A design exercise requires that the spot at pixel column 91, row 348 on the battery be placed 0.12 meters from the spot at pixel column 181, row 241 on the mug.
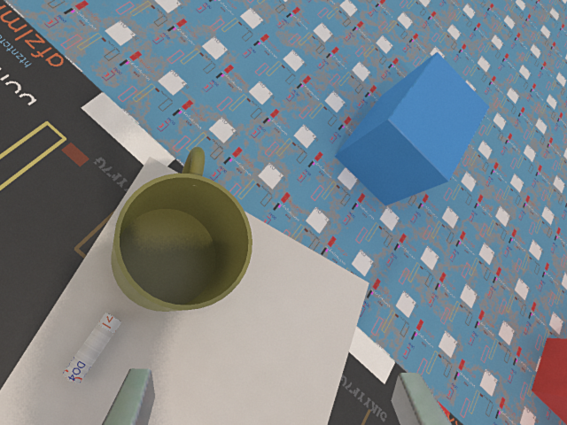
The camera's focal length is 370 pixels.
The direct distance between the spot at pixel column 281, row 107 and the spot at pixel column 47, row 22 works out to 0.9 meters.
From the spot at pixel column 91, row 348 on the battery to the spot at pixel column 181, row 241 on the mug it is 0.107 meters.
